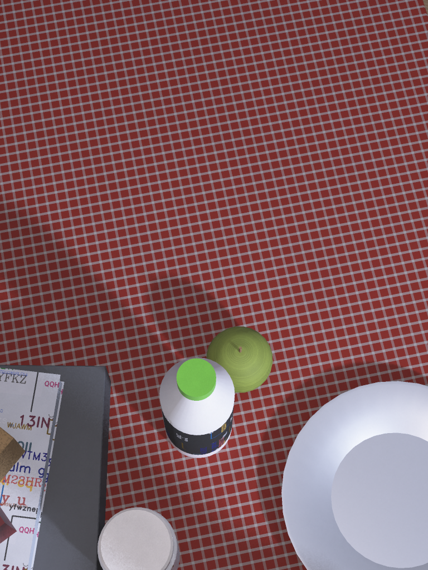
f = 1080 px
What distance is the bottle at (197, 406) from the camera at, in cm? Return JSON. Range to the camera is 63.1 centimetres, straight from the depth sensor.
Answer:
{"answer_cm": 63.1}
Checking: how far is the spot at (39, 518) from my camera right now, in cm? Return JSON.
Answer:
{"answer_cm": 67.6}
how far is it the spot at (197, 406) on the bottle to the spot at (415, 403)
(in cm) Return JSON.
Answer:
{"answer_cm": 17.9}
